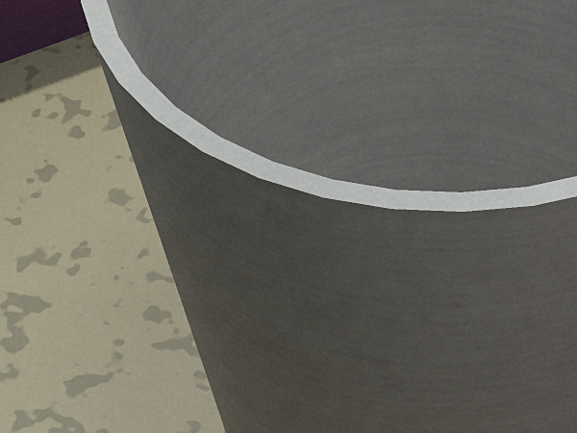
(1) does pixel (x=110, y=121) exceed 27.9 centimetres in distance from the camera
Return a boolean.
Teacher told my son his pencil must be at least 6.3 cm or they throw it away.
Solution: true
